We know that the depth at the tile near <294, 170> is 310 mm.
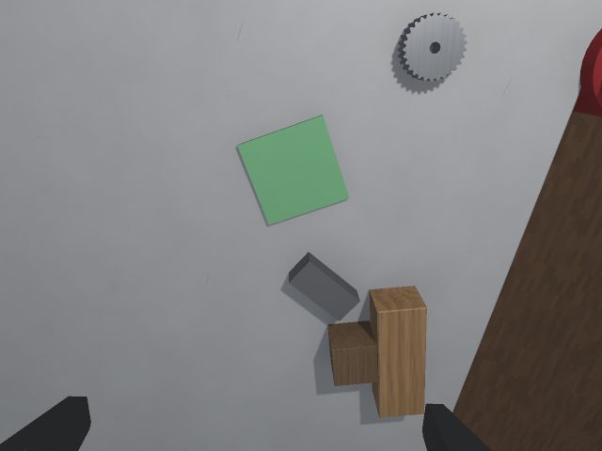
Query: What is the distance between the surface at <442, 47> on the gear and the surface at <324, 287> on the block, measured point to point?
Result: 179 mm
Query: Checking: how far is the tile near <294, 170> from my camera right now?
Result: 310 mm
